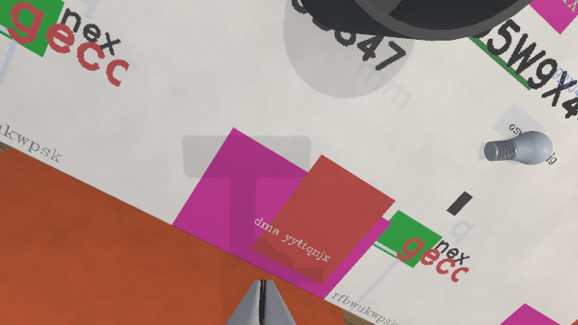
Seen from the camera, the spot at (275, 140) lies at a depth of 23 cm.
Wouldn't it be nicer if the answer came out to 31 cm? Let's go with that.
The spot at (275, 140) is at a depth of 23 cm.
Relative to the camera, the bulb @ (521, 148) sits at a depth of 22 cm.
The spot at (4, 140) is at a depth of 22 cm.
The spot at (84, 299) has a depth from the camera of 50 cm.
